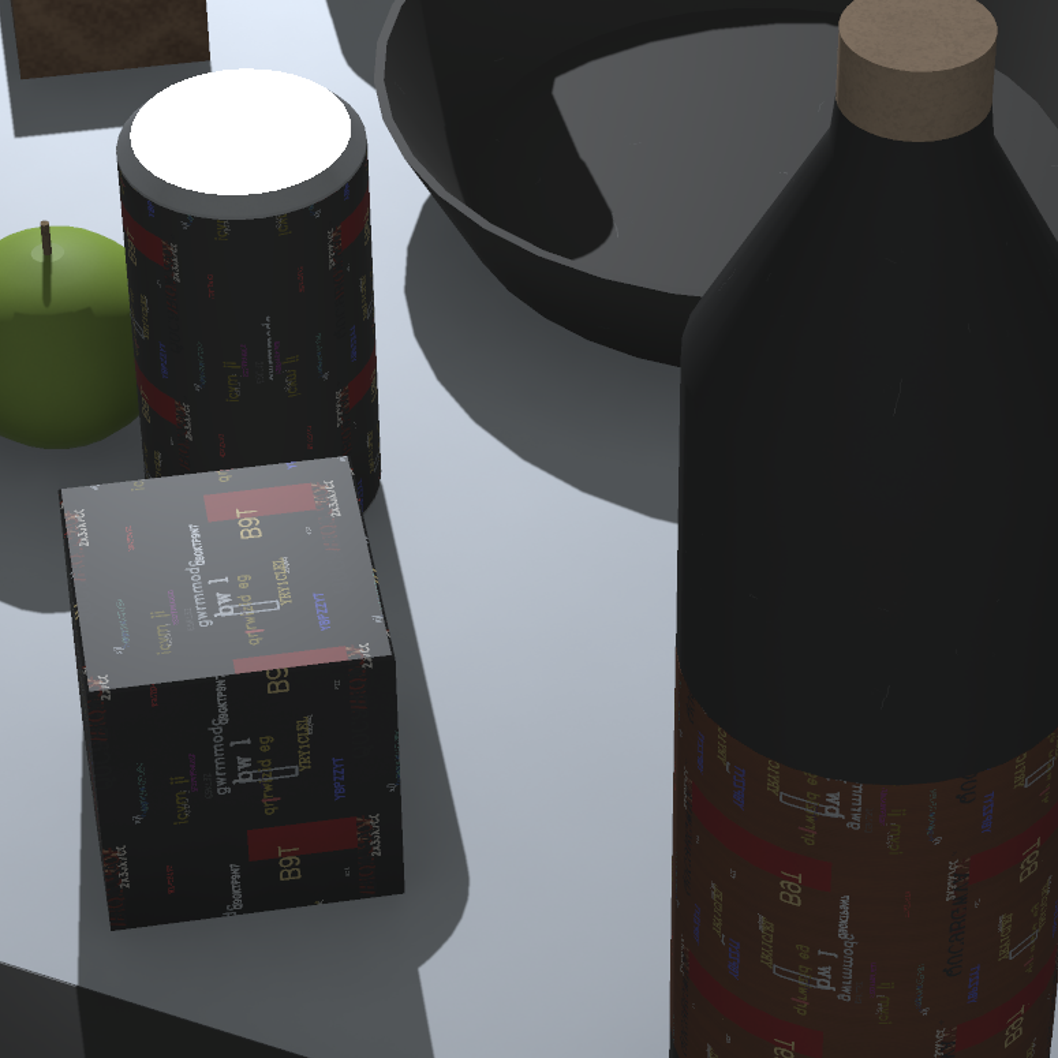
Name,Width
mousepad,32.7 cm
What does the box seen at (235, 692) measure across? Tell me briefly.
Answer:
Looks like 7.6 cm.
